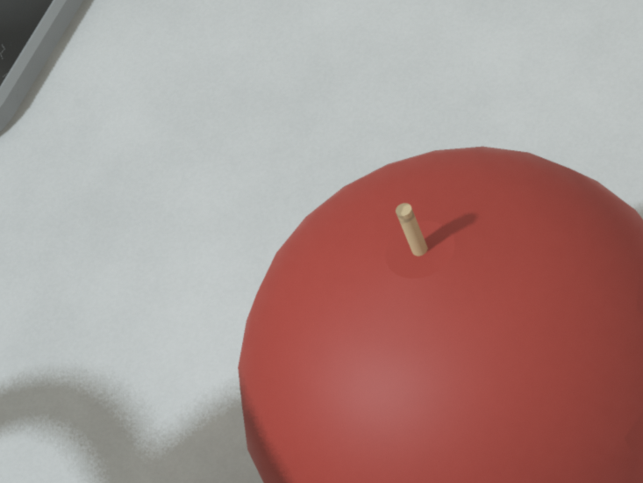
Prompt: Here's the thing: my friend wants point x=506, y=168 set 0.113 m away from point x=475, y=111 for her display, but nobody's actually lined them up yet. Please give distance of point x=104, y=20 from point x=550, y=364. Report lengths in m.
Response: 0.205 m.

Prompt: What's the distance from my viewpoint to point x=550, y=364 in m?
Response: 0.348 m.

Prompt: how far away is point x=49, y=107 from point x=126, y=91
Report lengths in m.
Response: 0.018 m.

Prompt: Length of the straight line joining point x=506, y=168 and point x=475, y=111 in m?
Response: 0.103 m.

